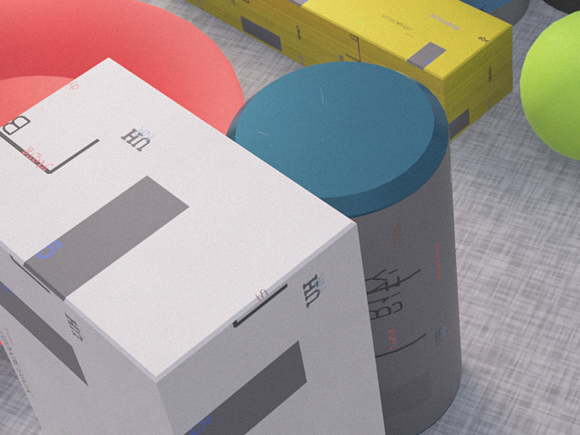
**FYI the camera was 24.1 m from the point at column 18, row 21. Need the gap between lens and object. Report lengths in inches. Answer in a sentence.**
I think there's been a mix-up: it looks like 24.1 inches, not 24.1 m.

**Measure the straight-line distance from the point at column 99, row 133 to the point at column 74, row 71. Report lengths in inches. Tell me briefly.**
Roughly 10.7 inches in a straight line.

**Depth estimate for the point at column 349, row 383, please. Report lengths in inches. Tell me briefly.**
13 inches or so.

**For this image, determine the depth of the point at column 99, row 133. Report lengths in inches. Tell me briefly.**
Roughly 13 inches.

